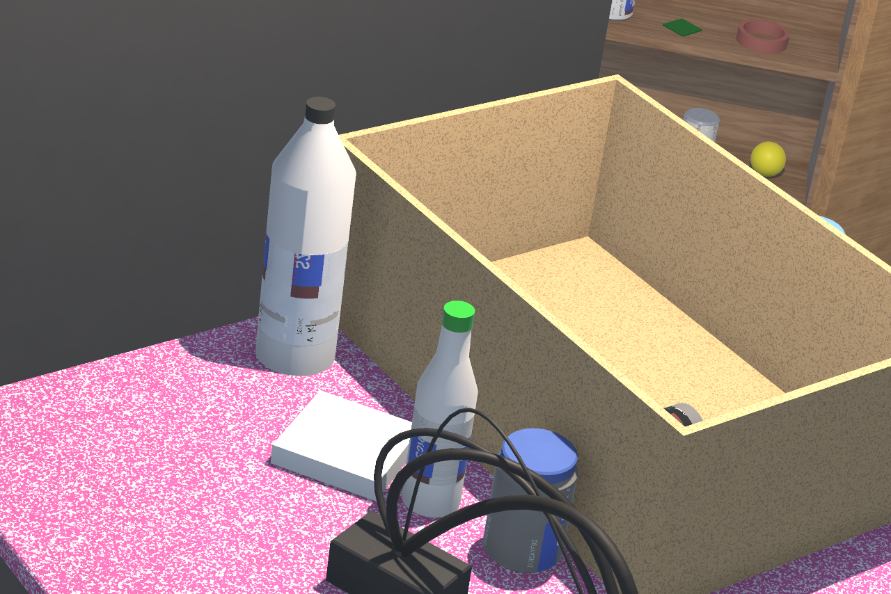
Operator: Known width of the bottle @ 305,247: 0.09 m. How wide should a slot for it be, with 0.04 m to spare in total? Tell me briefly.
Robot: That would be 0.13 m.
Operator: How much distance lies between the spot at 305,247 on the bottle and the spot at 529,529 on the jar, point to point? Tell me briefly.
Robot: Straight line: 0.41 m.
